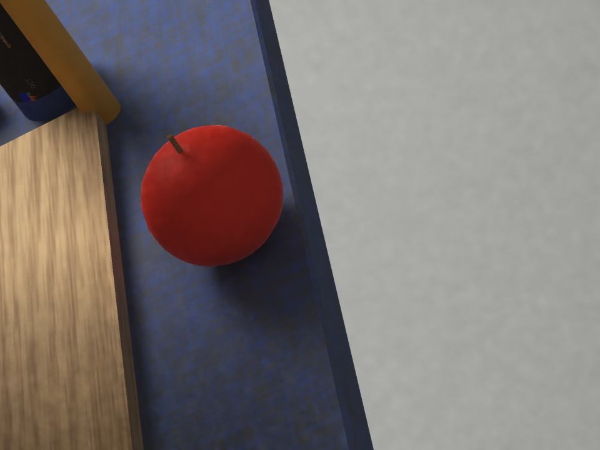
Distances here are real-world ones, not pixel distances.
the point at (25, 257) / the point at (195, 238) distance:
12.6 cm.
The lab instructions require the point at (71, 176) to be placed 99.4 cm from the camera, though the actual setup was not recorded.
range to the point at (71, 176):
97.5 cm.
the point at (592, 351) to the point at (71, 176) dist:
112 cm.
